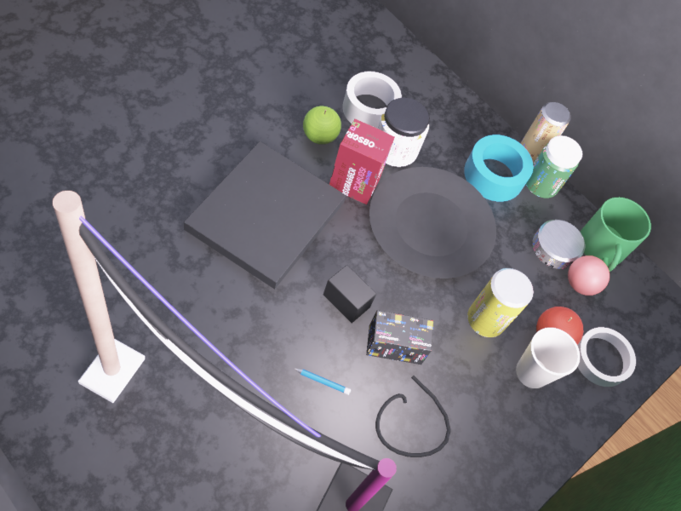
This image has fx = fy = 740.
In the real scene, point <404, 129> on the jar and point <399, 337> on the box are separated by 37 centimeters, point to point.
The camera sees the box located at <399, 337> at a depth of 111 centimeters.
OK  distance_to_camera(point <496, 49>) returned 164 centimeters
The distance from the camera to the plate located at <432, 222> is 129 centimeters.
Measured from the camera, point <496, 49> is 164 centimeters away.
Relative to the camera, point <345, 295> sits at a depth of 114 centimeters.
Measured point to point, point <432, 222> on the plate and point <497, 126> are 28 centimeters apart.
